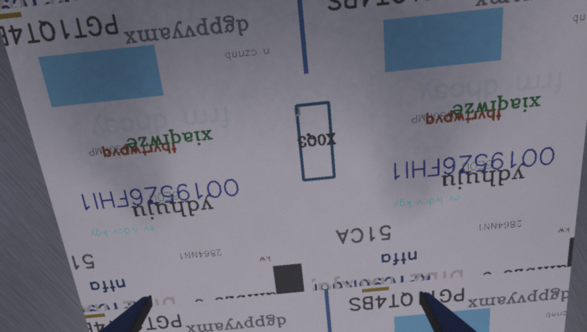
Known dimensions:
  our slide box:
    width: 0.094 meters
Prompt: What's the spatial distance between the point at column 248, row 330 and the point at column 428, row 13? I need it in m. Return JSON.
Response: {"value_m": 0.149}

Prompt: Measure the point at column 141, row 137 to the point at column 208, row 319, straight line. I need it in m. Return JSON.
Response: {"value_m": 0.084}

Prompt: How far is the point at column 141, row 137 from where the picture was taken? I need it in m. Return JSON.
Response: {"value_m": 0.158}

